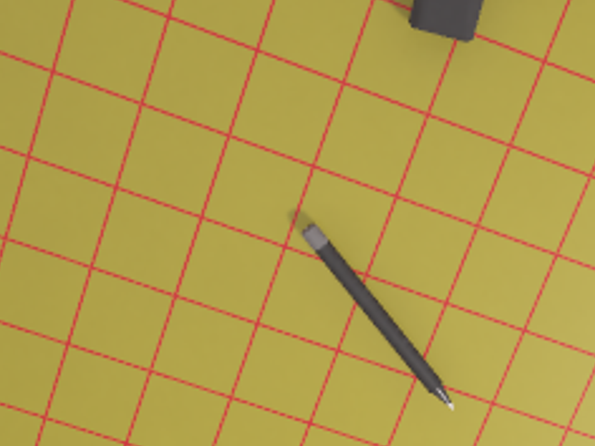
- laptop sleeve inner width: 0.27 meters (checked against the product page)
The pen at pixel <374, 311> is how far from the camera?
0.404 meters
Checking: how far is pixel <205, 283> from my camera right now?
0.416 meters
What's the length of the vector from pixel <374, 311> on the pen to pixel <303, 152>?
0.077 meters
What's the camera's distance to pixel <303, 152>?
0.398 meters
